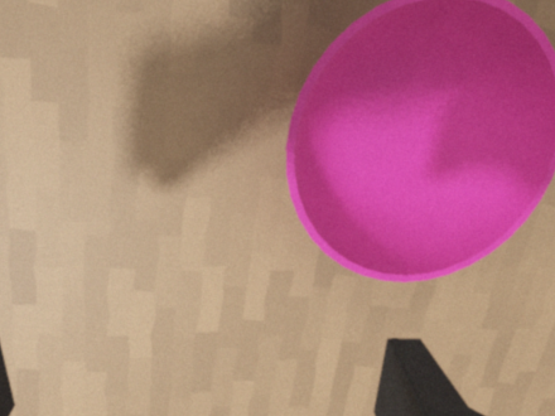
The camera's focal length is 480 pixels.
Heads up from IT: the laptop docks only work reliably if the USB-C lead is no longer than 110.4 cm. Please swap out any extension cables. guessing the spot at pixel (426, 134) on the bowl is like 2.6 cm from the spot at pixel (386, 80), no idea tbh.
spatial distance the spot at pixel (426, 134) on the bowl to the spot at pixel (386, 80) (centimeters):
2.9
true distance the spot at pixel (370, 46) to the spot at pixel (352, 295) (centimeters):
10.8
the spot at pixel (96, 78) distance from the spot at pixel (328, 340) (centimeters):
15.4
